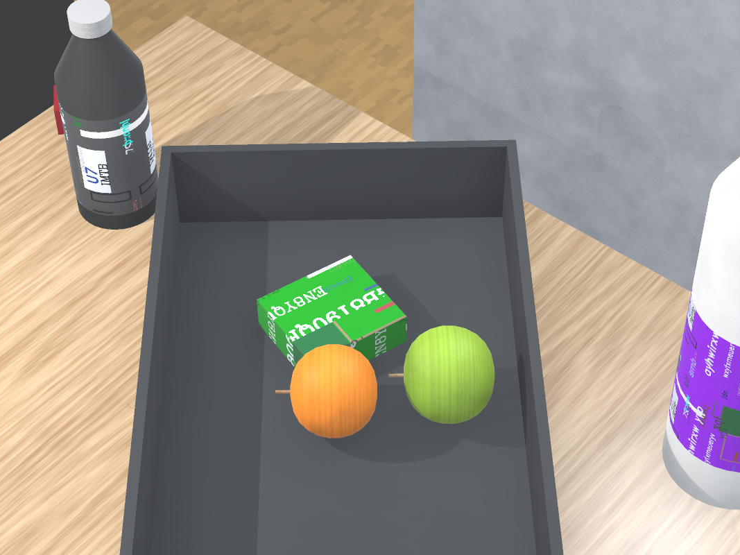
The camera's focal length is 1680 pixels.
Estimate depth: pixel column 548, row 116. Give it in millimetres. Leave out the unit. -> 1735
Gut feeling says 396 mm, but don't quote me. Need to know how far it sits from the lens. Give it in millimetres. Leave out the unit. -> 1735
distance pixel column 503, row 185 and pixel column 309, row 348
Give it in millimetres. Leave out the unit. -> 211
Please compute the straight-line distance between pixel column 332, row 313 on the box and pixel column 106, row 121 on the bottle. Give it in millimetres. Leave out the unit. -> 213
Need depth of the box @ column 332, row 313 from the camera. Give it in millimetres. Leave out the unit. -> 1174
